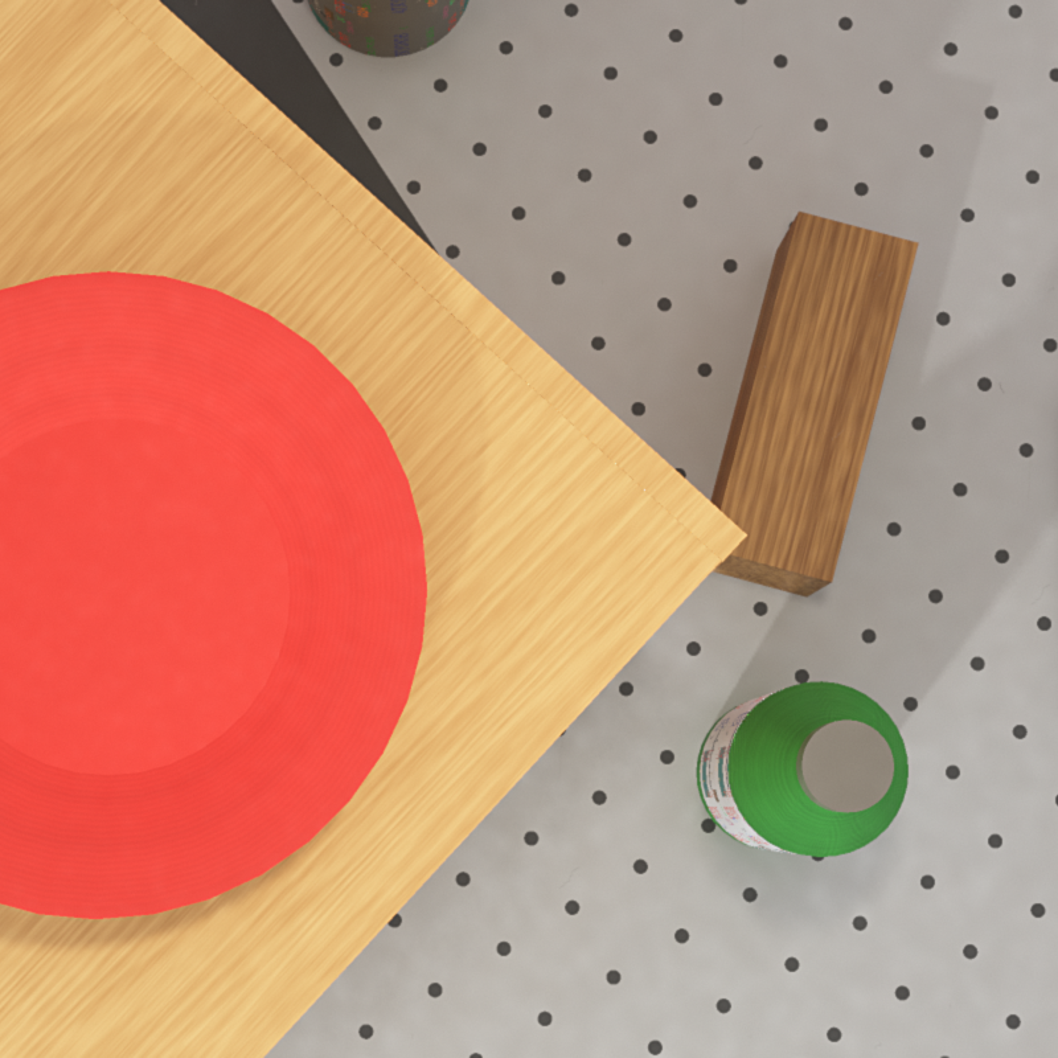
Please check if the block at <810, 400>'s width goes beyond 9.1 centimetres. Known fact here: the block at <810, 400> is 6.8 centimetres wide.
nope
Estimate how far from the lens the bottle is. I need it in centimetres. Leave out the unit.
96.9
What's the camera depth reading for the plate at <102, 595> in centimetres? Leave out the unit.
78.9
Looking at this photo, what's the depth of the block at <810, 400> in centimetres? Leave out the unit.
114.4
